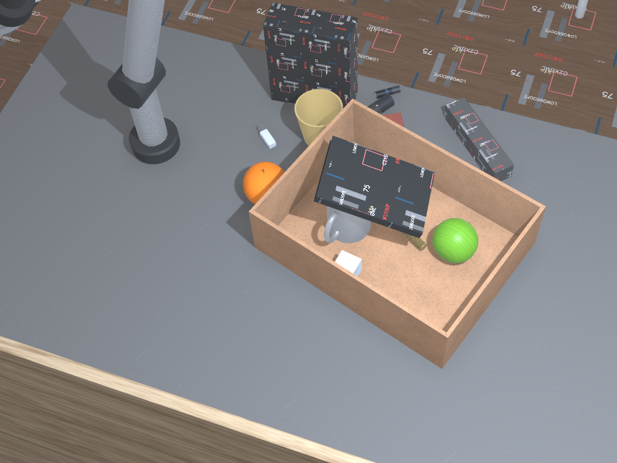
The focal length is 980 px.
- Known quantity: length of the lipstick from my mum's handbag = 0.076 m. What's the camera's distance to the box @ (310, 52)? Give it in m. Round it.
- approx. 1.8 m
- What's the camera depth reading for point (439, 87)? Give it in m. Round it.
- approx. 3 m
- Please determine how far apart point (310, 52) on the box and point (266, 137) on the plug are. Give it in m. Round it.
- approx. 0.2 m
